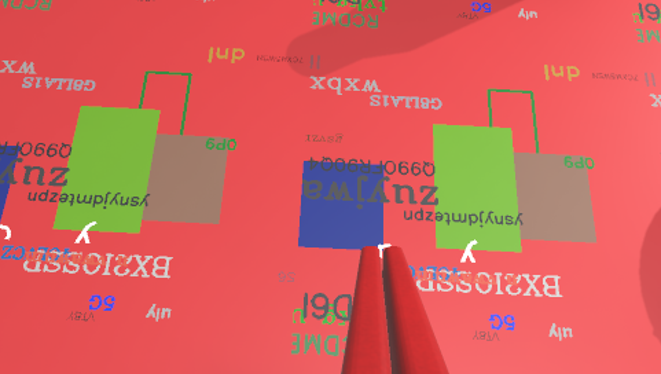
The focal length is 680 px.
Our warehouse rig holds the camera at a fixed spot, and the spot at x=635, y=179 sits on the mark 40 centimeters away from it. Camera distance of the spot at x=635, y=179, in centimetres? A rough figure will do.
40 centimeters

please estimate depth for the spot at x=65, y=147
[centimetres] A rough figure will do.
approx. 40 centimeters

